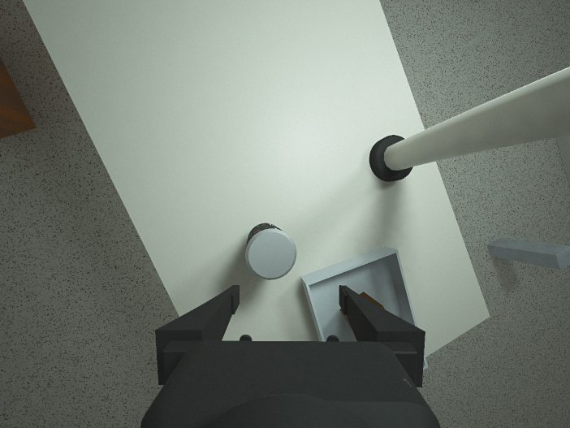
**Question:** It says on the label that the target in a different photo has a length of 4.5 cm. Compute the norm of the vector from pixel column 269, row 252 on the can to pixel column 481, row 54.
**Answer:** around 241.3 cm

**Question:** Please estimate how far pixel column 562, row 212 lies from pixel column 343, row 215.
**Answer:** around 264.7 cm

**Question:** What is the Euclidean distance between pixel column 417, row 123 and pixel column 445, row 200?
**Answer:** around 17.7 cm

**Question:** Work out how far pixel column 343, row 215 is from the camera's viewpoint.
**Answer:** around 39.7 cm

